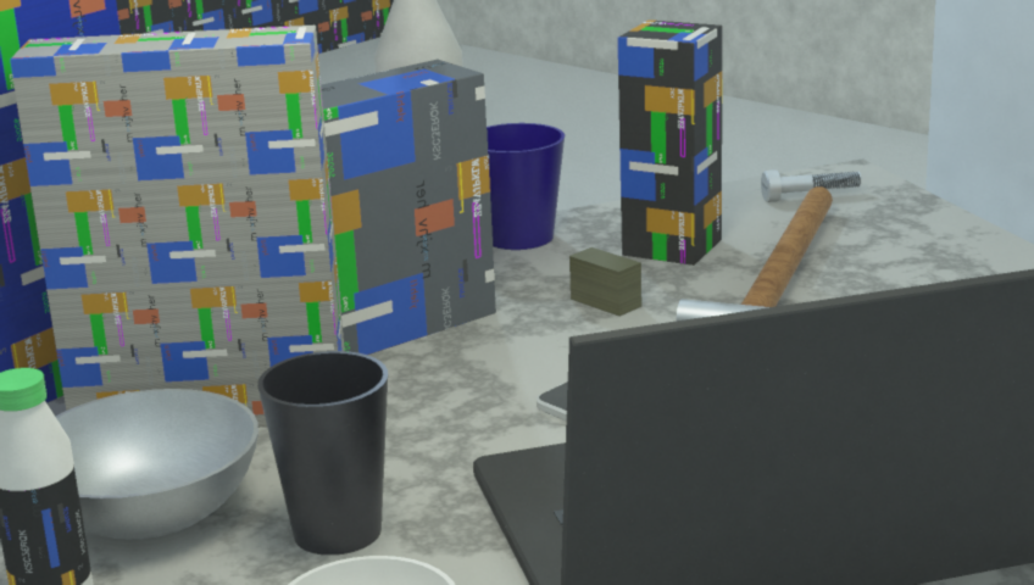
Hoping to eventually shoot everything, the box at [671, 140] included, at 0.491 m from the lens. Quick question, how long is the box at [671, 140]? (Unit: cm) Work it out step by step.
Distance from the camera ≈ 145.7 cm
Opposite edges: (670, 22), (670, 261)
Size in pixels = 261 - 22 = 239 px
Focal length ≈ 1680 px
Real size = distance from the camera * size in pixels / focal length = 145.7 * 239 / 1680 = 20.7 cm
